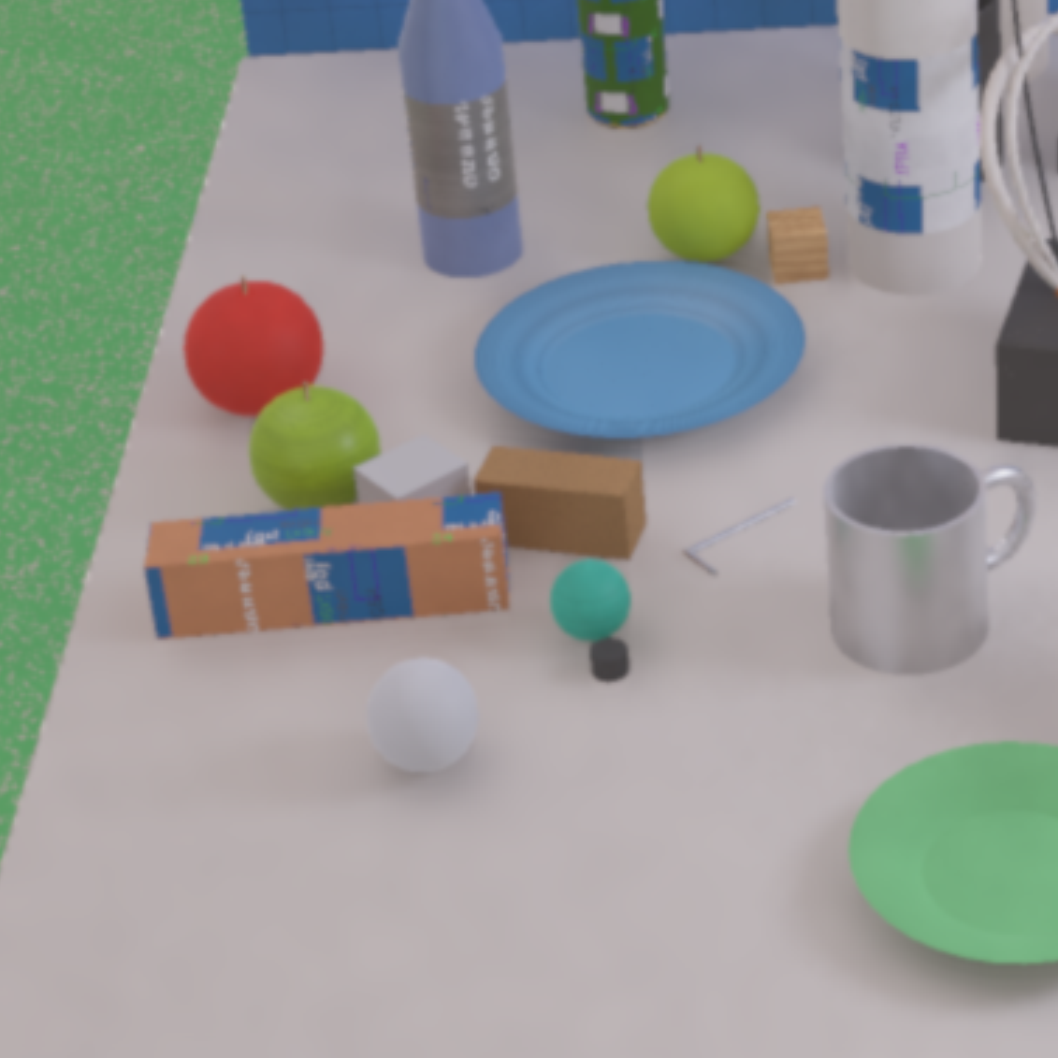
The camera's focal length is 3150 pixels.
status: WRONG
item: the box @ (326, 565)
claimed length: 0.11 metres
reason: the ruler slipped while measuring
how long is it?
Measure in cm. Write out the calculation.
Distance ~ 153.6 cm
Opposite edges: (148, 581), (506, 551)
Size in the image = sqrt((506 - 148)**2 + (581 - 551)**2) = 359 px
Real size = distance * size in the image / focal length = 153.6 * 359 / 3150 = 17.5 cm
